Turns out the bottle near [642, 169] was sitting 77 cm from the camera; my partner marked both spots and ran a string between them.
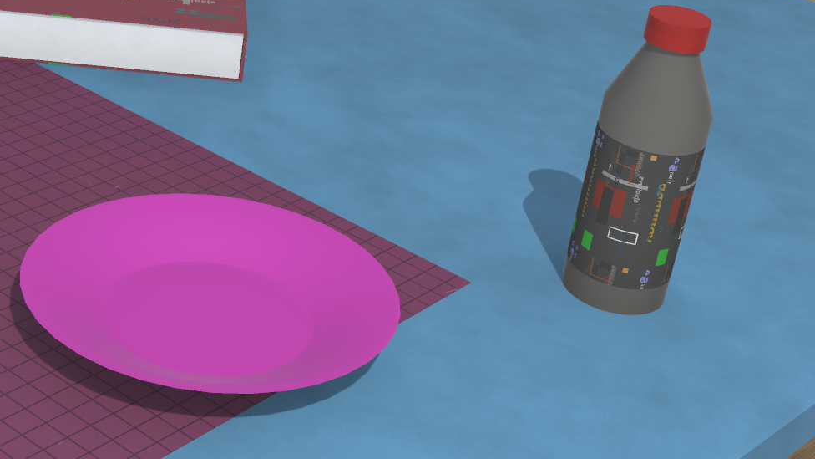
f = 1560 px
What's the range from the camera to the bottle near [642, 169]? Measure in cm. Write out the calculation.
Distance from the camera = 77.0 cm (from the question)
Answer: 77.0 cm
